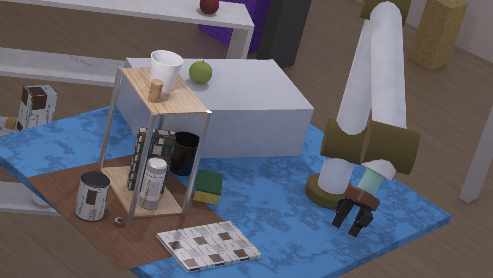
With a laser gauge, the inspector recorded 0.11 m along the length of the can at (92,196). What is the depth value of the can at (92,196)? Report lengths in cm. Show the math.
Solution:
Physical size = 11.0 cm (given)
Opposite edges: (87, 221), (97, 171)
Size in pixels = sqrt((97 - 87)**2 + (221 - 171)**2) = 51 px
Focal length ~ 1290 px
Distance = focal length * physical size / size in pixels = 1290 * 11.0 / 51 = 278.2 cm
